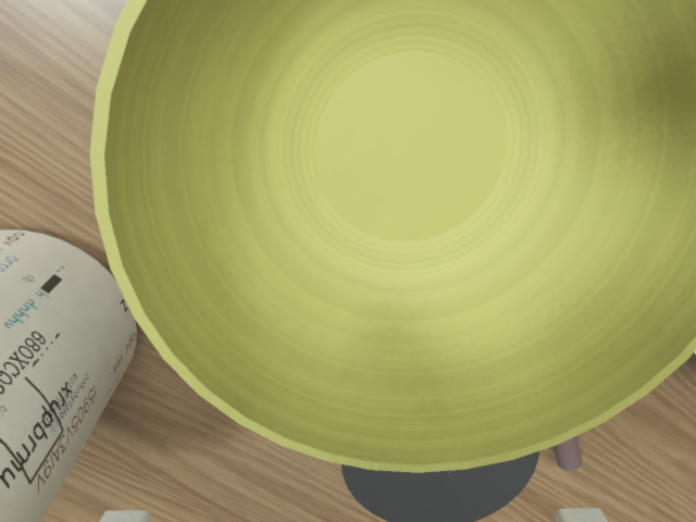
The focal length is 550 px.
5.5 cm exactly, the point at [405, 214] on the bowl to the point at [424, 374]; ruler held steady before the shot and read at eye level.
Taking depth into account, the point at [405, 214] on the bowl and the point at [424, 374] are 5.5 cm apart.
